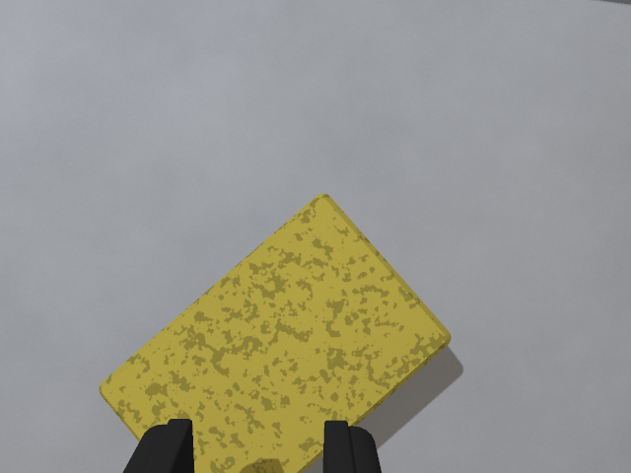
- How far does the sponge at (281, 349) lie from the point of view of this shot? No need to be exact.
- around 15 centimetres
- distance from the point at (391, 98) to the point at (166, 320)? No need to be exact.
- around 13 centimetres
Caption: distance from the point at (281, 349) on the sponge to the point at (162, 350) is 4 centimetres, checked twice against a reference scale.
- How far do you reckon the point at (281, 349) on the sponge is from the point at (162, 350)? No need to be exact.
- 4 centimetres
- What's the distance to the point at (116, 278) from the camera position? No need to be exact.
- around 18 centimetres
